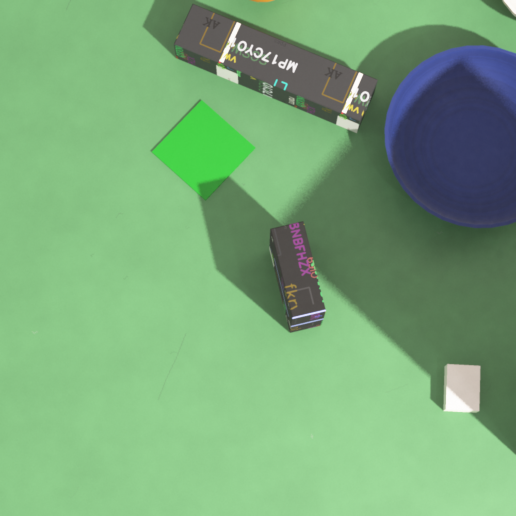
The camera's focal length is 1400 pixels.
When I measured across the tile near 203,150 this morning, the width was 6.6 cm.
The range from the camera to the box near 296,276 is 115.7 cm.
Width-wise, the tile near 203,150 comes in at 6.6 cm.
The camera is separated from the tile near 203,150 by 126.3 cm.
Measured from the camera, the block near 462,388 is 120.7 cm away.
